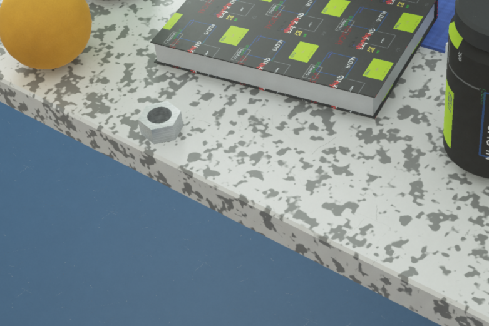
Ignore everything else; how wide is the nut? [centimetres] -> 2.9
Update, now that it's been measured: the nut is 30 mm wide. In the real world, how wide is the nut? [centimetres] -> 3
